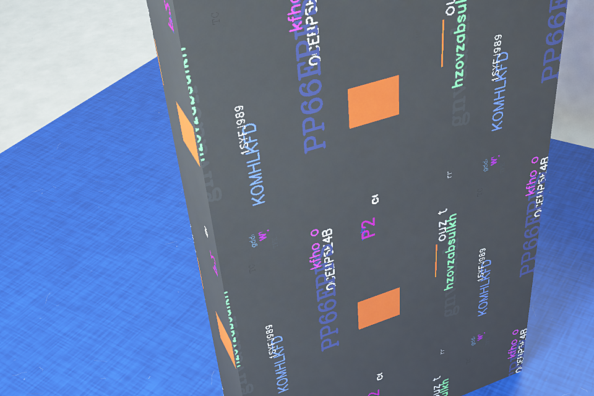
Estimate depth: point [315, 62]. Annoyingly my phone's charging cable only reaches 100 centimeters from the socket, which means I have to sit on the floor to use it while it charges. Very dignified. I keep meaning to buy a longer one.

33.4 centimeters.

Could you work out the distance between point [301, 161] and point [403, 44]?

6.7 centimeters.

